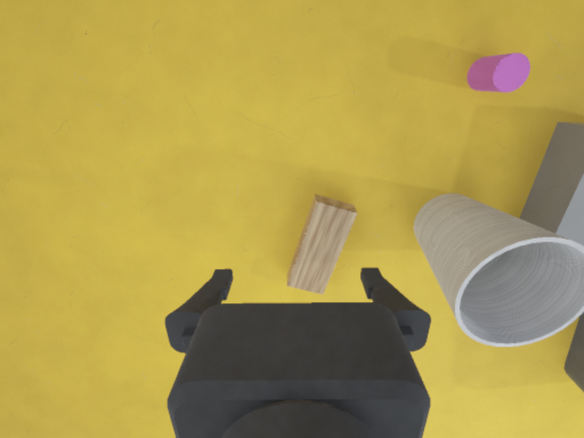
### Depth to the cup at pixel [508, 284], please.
Around 9.4 inches.

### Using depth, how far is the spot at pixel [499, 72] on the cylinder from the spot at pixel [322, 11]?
Around 5.1 inches.

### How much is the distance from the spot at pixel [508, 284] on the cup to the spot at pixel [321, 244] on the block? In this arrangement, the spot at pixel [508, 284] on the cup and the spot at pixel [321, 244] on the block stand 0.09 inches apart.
I think there's been a mix-up: it looks like 6.1 inches, not 0.09 inches.

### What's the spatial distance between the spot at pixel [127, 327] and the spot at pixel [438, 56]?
Around 16.2 inches.

